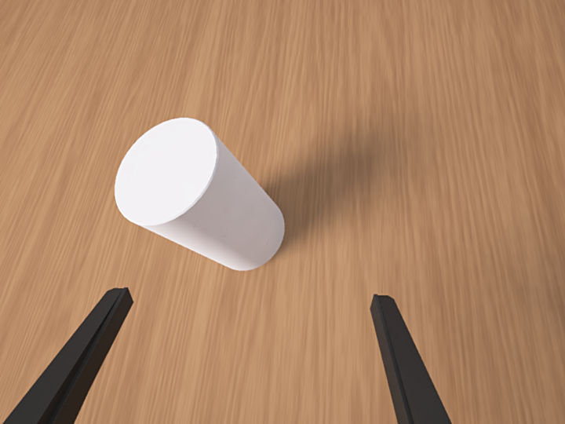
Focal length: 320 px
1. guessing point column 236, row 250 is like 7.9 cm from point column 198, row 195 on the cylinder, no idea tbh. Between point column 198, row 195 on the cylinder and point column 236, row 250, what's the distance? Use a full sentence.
The distance from point column 198, row 195 on the cylinder to point column 236, row 250 is 4.7 cm.
